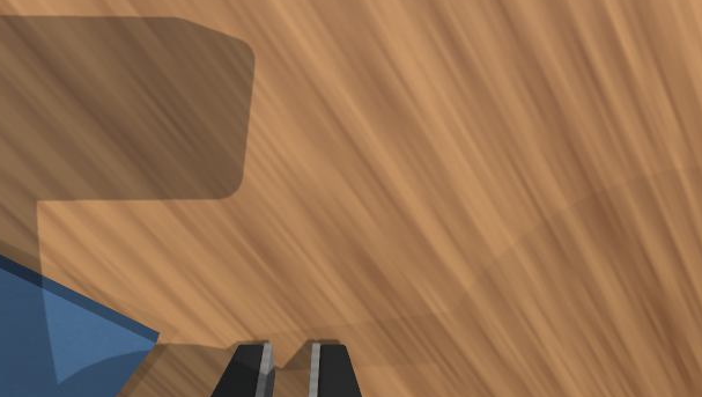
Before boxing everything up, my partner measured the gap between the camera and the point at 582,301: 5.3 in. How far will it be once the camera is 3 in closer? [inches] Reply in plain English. That comes to 2.3 in.
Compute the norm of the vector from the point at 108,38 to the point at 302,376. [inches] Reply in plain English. As the crow flies, the point at 108,38 to the point at 302,376 is 3.5 in.
